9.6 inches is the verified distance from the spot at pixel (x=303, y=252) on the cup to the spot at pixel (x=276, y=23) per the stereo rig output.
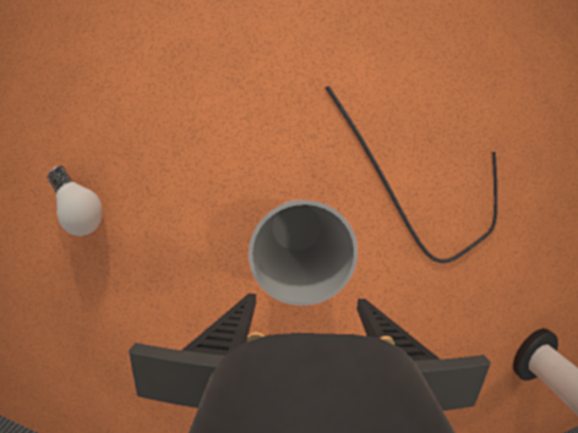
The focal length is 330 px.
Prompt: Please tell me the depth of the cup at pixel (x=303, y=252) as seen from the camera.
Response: Approximately 13.1 inches.

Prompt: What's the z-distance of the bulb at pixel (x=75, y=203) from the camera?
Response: Approximately 11.1 inches.

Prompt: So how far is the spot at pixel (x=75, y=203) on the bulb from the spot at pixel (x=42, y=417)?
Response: Approximately 17.7 inches.

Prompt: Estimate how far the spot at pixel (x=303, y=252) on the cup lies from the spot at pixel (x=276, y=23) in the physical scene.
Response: 9.6 inches.

